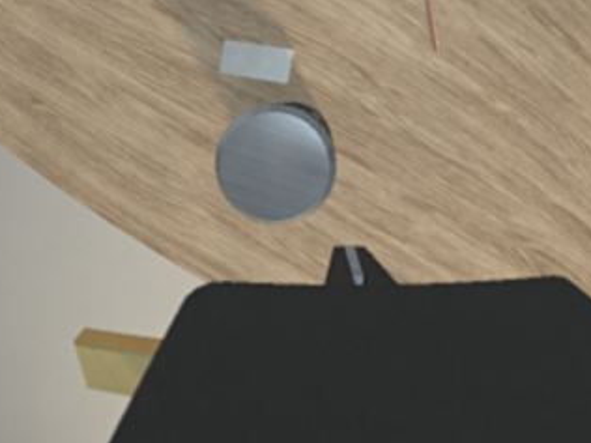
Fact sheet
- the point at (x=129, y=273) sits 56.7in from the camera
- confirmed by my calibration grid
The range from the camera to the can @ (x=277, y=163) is 10.2in.
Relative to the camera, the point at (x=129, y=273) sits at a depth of 56.7in.
